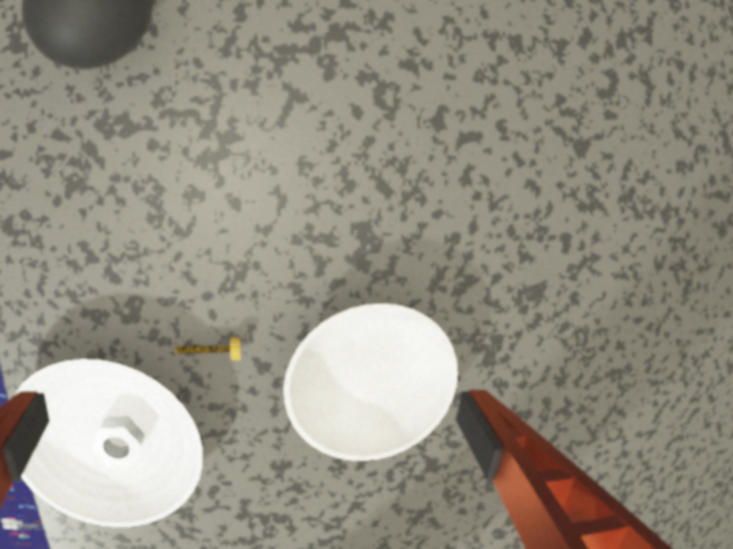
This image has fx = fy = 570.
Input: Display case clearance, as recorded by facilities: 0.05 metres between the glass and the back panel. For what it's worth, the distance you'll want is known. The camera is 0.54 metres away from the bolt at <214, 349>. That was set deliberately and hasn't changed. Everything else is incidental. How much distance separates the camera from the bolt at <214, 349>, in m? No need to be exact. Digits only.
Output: 0.54
